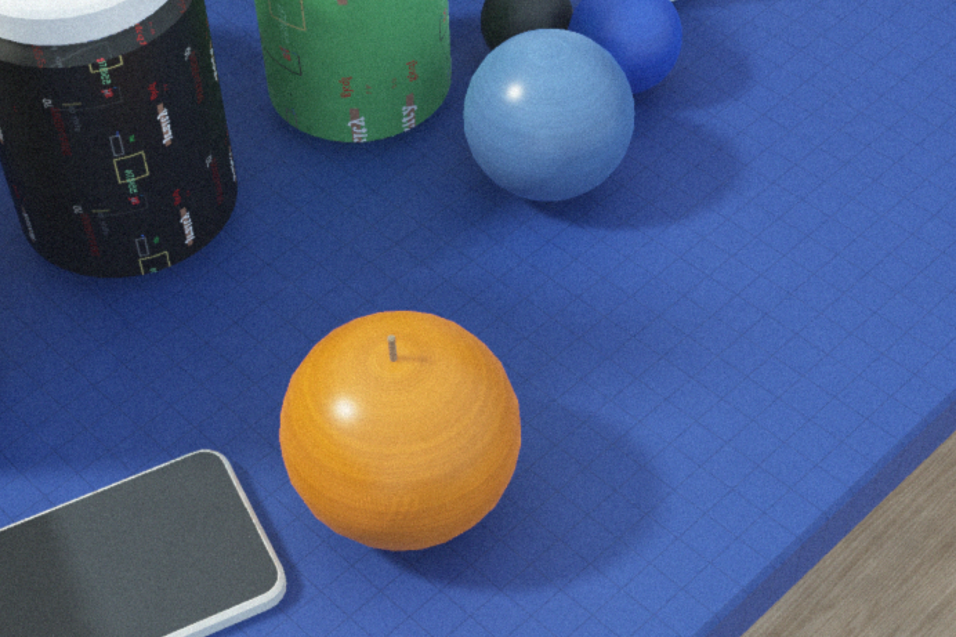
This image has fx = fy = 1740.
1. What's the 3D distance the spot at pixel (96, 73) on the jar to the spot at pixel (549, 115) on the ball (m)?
Approximately 0.167 meters.
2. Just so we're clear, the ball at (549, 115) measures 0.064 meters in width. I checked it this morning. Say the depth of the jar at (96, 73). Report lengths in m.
Approximately 0.595 meters.
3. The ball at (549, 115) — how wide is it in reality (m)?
0.064 meters.
